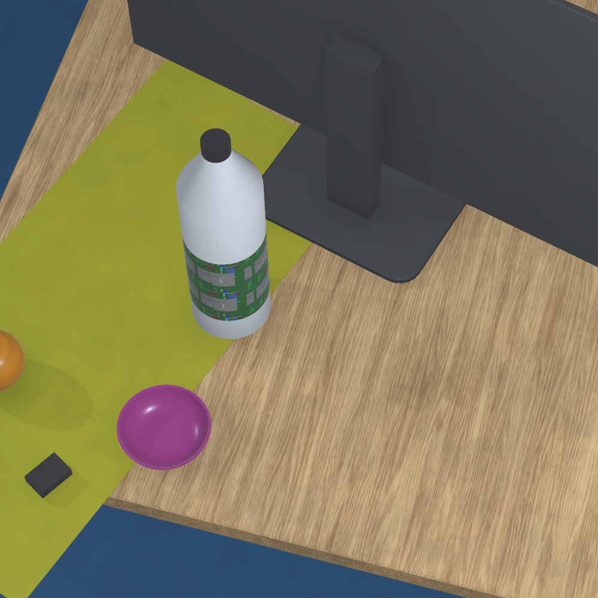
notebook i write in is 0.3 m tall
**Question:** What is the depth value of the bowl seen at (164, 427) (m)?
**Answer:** 1.97 m

